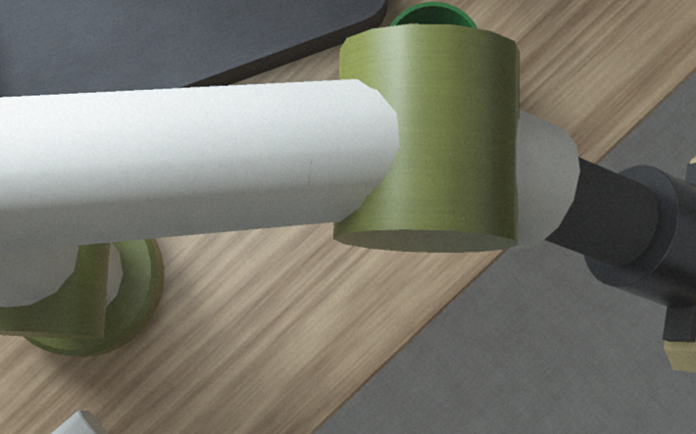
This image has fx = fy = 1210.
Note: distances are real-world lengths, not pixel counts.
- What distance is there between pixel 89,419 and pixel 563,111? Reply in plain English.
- Going straight from pixel 89,419 to pixel 563,111 covers 41.2 centimeters.
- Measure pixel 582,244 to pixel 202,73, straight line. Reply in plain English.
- Pixel 582,244 and pixel 202,73 are 37.9 centimeters apart.
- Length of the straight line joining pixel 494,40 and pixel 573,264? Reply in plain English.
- A straight line from pixel 494,40 to pixel 573,264 would be 96.9 centimeters long.
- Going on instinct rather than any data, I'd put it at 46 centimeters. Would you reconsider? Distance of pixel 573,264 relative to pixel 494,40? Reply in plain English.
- The direct distance between pixel 494,40 and pixel 573,264 works out to 96.9 centimeters.
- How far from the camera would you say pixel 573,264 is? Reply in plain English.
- Pixel 573,264 has a depth from the camera of 151.2 centimeters.
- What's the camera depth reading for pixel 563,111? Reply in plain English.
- The depth of pixel 563,111 is 90.7 centimeters.
